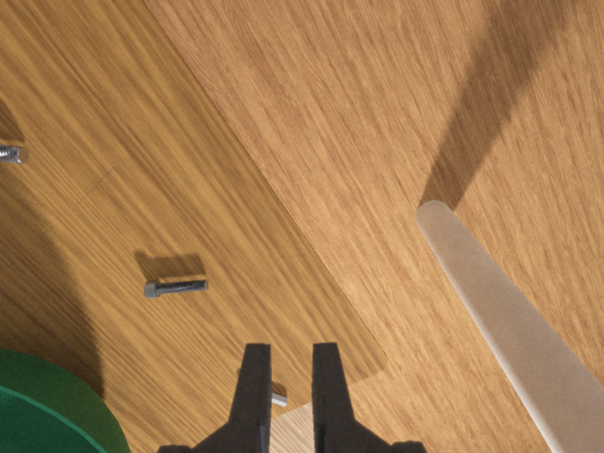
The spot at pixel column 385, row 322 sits 46 inches from the camera.
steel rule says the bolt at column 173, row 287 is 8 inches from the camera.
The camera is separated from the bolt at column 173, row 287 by 8 inches.
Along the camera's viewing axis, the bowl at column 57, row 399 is 7 inches out.
